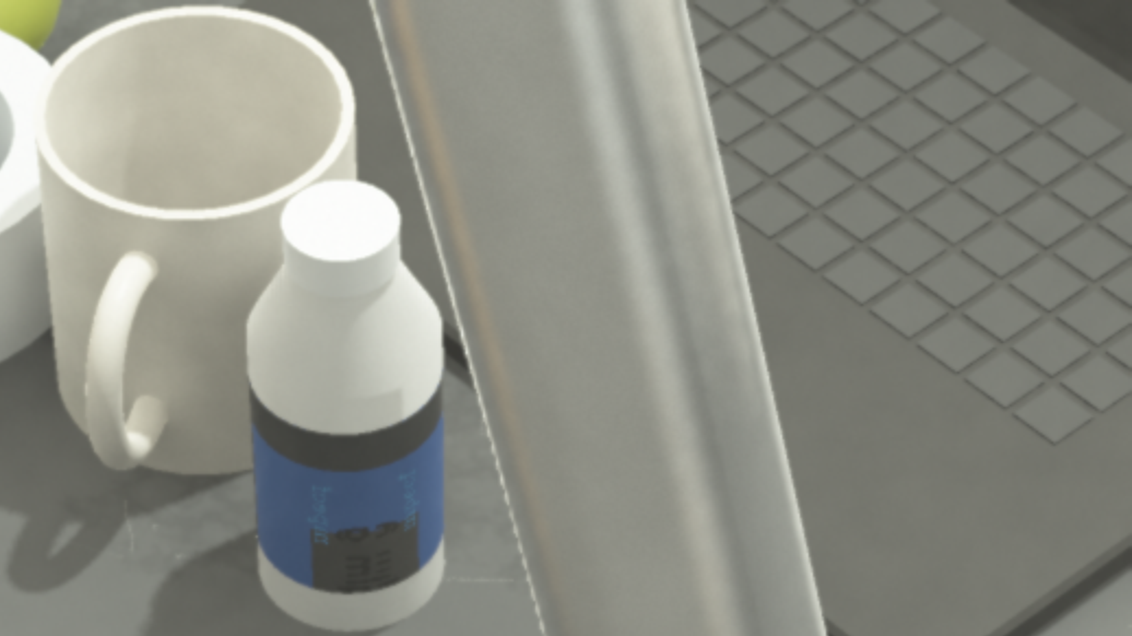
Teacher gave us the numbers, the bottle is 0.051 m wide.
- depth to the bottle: 1.18 m
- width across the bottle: 0.051 m
